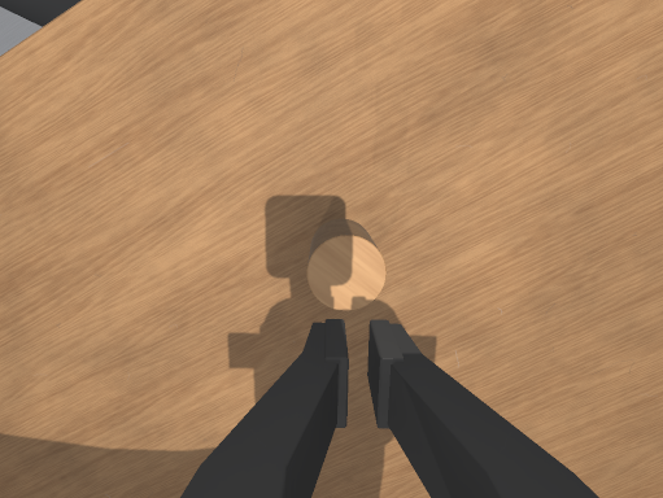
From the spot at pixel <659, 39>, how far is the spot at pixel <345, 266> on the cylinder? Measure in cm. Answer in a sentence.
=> It comes to 22 centimeters.
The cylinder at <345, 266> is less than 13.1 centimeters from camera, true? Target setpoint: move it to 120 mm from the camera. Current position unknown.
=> no
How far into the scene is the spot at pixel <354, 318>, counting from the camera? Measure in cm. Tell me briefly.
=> About 23.6 centimeters.
